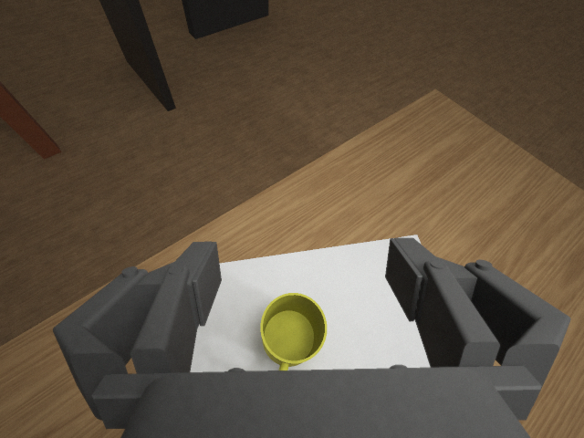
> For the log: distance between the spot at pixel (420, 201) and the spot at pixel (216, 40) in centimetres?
212.8 cm.
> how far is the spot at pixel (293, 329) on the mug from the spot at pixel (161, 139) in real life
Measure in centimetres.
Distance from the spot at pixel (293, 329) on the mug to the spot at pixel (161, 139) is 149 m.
That 149 m doesn't fit this picture. I'd estimate 149 cm.
